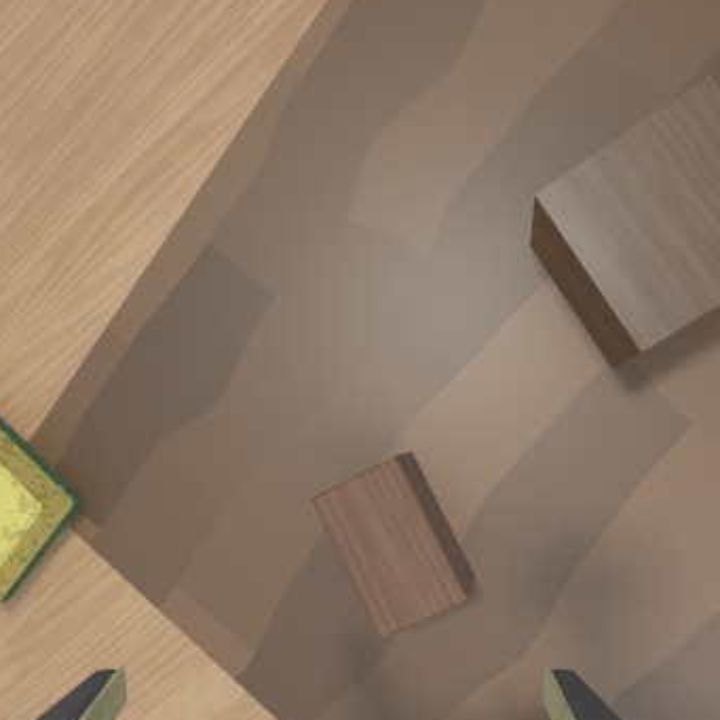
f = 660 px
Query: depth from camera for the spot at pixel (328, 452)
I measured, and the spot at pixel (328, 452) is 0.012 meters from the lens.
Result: That 0.012 meters doesn't fit this picture. I'd estimate 0.275 meters.
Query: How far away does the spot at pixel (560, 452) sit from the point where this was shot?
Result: about 0.254 meters
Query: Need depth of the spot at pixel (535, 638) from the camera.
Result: about 0.248 meters
